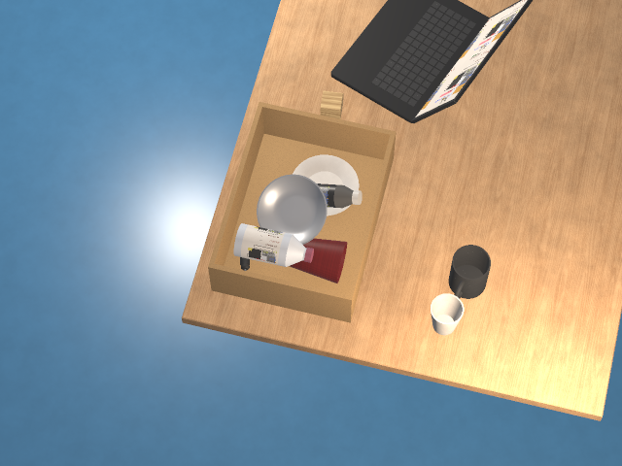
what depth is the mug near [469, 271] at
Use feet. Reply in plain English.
The distance between the lens and the mug near [469, 271] is 10.8 feet.
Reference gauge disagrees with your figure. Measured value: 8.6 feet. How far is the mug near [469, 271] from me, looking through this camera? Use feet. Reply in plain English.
The range from the camera to the mug near [469, 271] is 8.6 feet.
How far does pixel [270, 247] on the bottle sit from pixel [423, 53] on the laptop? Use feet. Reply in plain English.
Going straight from pixel [423, 53] on the laptop to pixel [270, 247] on the bottle covers 1.7 feet.
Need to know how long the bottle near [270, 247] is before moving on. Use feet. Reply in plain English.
The overall length of the bottle near [270, 247] works out to 0.4 feet.
